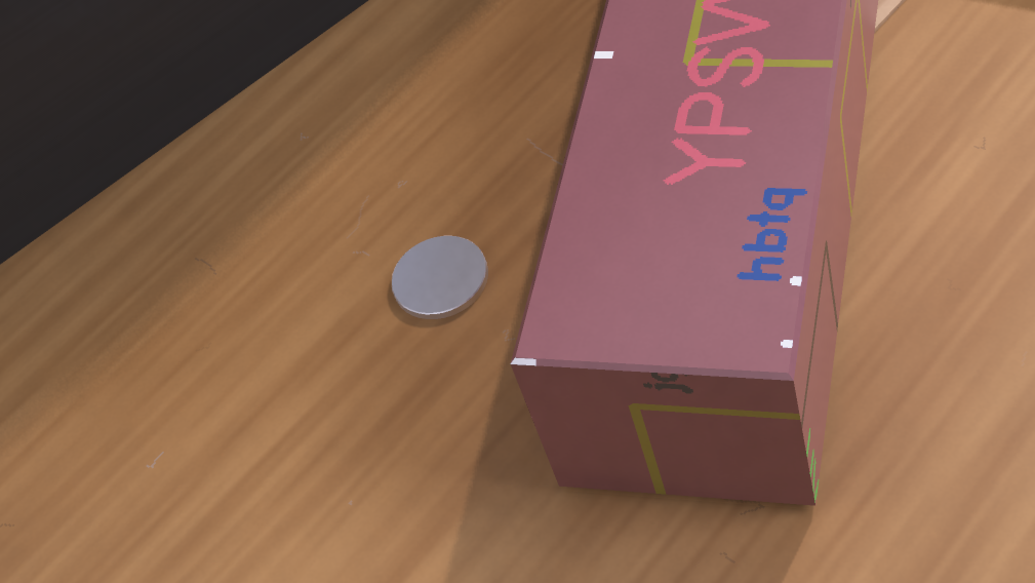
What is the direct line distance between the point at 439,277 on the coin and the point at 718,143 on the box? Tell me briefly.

Looks like 2.7 in.

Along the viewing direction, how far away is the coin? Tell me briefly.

About 12.7 in from the camera.

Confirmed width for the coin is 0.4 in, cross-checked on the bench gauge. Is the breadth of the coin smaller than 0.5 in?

Yes.

